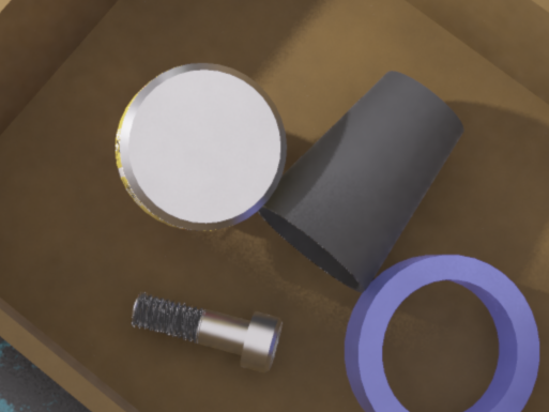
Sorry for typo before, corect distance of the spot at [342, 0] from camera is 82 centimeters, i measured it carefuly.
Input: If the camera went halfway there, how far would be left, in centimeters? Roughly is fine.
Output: 41 centimeters
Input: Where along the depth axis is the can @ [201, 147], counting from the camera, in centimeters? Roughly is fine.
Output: 70 centimeters
